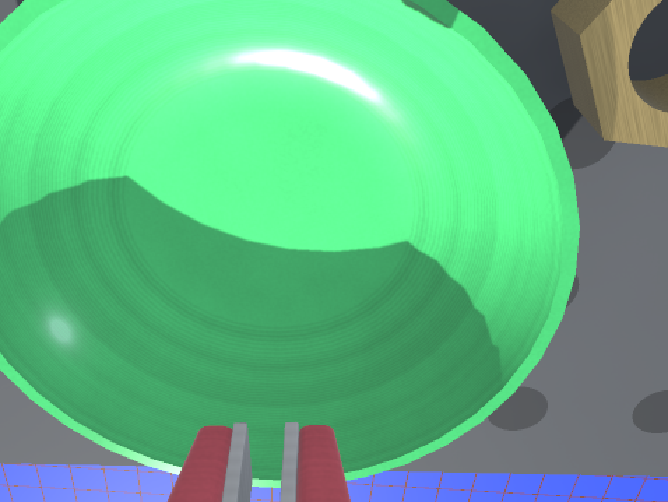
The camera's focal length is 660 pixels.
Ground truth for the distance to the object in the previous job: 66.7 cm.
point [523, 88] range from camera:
11.4 cm
